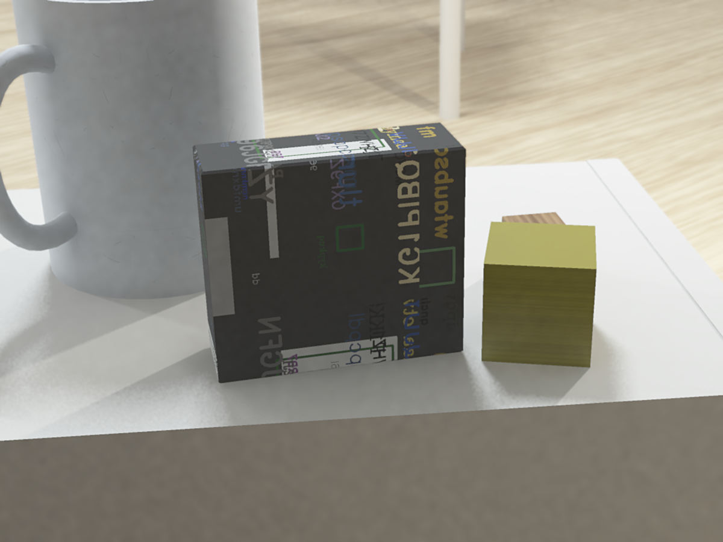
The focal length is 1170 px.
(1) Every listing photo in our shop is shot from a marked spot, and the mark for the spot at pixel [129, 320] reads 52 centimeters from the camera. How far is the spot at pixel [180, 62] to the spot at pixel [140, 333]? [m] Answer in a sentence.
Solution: I get 0.118 metres.
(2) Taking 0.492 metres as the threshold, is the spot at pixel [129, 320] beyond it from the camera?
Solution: Yep.
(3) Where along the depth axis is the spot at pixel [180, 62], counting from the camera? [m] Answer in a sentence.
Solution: That's 0.499 metres.
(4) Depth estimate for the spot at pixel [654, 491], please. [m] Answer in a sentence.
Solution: It's 0.467 metres away.
